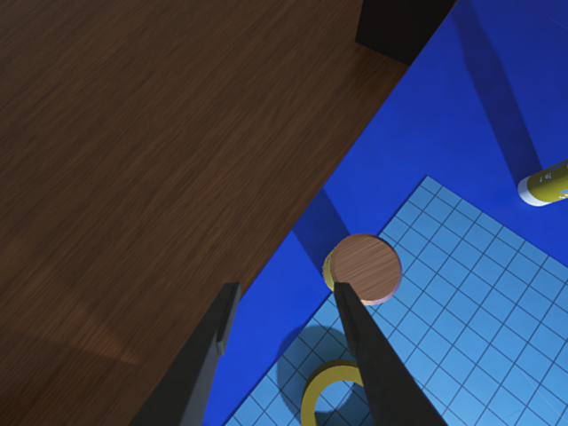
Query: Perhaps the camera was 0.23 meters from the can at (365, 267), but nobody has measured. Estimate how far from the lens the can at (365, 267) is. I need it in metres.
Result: 0.22 meters
